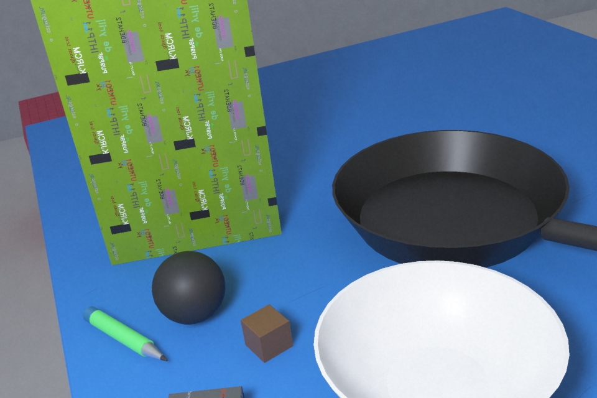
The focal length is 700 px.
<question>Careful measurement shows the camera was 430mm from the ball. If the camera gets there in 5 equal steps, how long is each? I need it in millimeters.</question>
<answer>86mm</answer>
